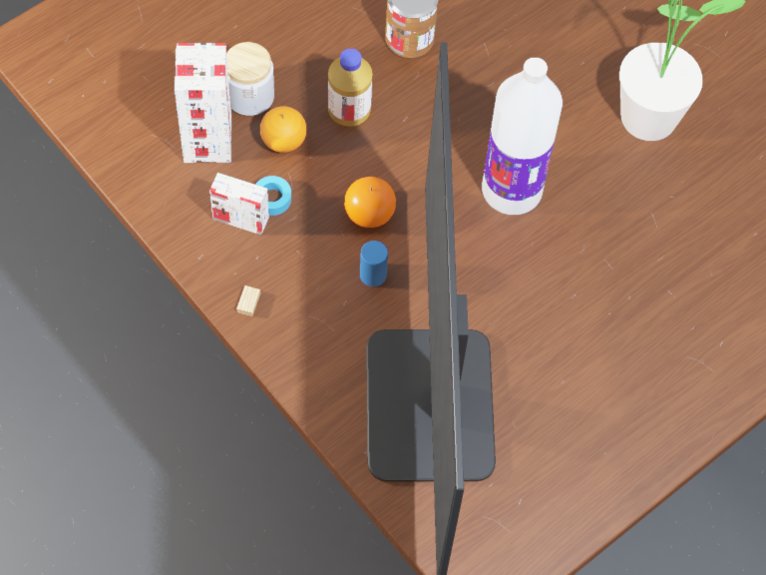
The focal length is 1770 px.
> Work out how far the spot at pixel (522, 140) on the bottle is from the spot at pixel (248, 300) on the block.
about 44cm
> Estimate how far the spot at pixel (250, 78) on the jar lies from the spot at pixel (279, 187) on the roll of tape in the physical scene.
about 16cm
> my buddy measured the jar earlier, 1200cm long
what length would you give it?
That 1200cm doesn't fit this picture. I'd estimate 11cm.
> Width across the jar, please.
about 6cm
